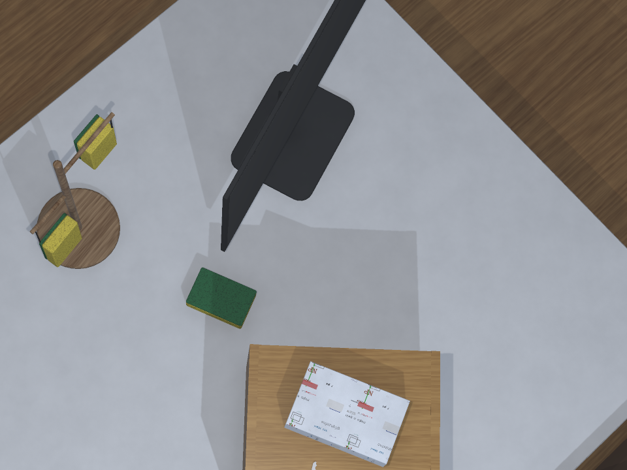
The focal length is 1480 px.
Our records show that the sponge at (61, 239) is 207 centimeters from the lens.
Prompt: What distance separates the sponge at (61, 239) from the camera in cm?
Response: 207 centimeters

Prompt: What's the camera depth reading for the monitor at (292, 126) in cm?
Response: approximately 216 centimeters

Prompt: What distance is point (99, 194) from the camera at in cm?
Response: approximately 221 centimeters

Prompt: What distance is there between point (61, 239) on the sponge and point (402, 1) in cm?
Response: approximately 114 centimeters

